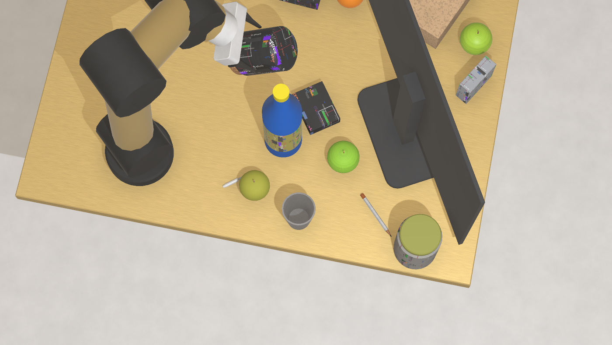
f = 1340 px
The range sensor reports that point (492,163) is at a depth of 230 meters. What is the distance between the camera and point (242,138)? About 2.7 meters
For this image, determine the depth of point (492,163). That 230 meters doesn't fit this picture. I'd estimate 3.43 meters.
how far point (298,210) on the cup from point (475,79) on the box About 0.44 meters
